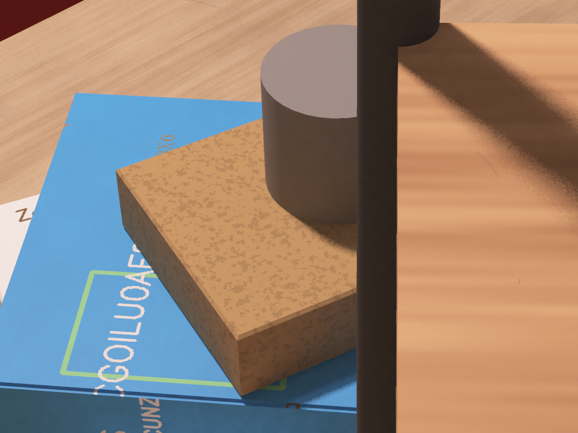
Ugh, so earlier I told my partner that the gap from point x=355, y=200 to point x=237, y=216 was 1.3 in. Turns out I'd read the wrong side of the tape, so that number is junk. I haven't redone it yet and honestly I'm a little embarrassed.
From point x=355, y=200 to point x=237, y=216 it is 1.2 in.
